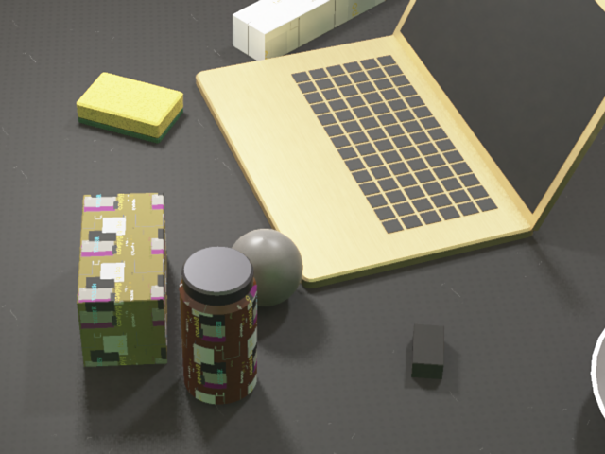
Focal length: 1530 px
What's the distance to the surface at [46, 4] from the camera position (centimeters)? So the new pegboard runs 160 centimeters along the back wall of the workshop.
169.5 centimeters.

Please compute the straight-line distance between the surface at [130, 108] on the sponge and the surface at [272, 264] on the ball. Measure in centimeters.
29.9 centimeters.

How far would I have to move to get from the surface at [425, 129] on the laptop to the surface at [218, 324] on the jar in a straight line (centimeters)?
41.7 centimeters.

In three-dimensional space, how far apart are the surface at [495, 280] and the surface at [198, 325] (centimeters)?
31.1 centimeters.

